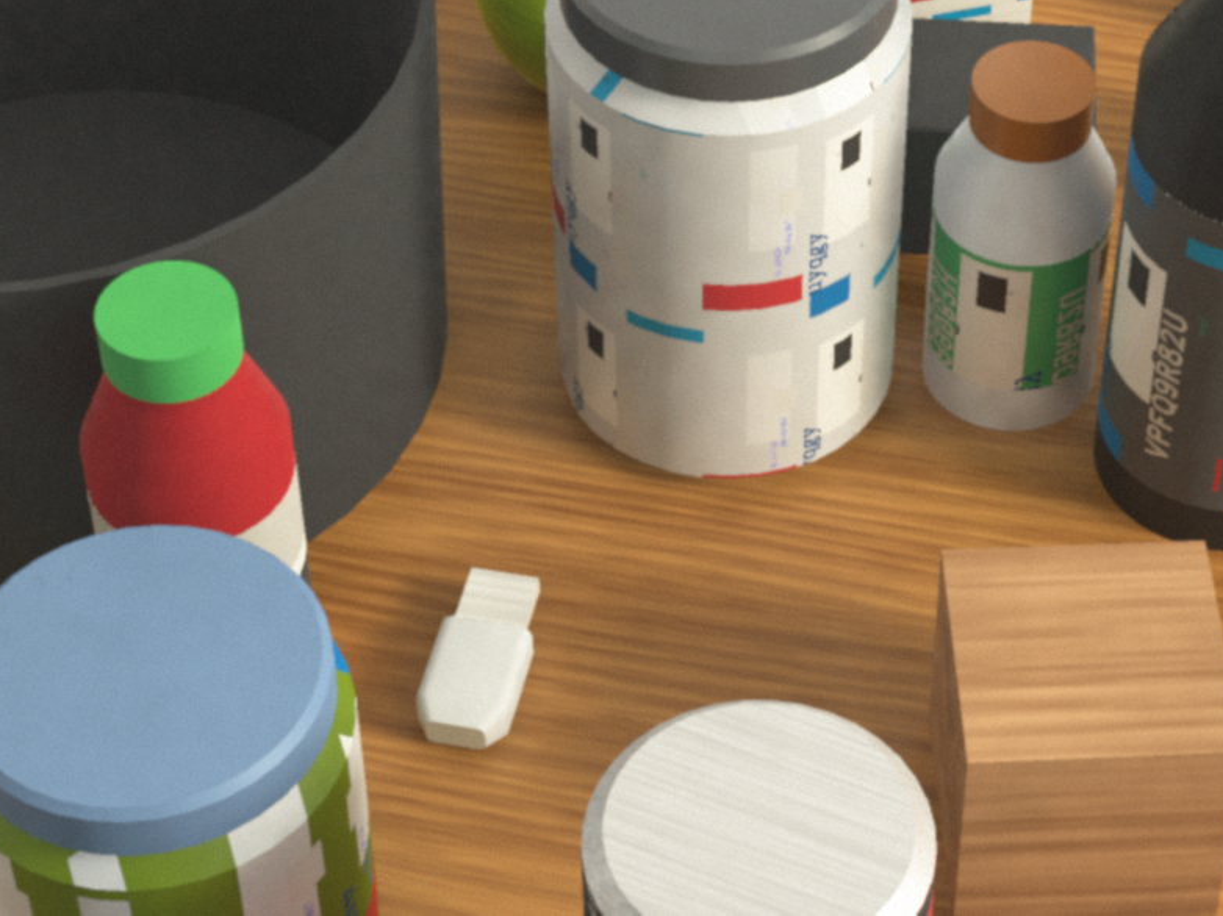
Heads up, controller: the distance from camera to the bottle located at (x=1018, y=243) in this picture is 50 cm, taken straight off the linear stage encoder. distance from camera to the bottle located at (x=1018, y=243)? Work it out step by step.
Depth = 50.0 cm (as stated)
So the depth is 50.0 cm.
